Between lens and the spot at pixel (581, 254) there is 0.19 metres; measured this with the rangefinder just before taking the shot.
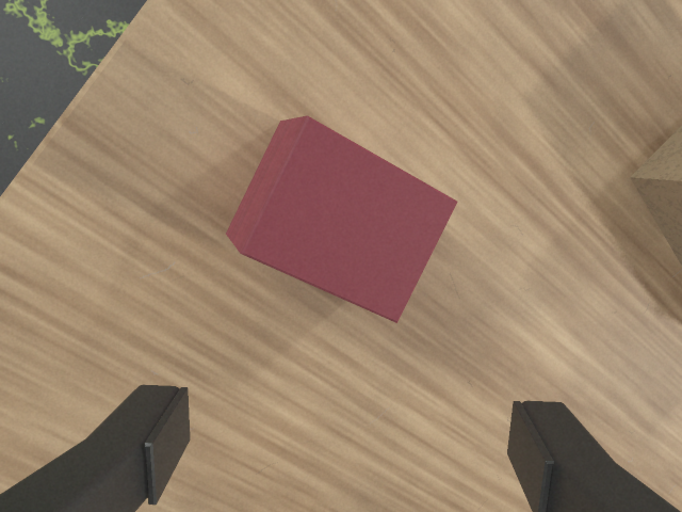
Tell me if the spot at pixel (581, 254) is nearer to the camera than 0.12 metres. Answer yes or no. no
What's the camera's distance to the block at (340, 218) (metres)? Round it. about 0.13 metres
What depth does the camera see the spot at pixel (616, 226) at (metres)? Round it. about 0.19 metres
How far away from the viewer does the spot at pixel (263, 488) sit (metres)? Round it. about 0.17 metres
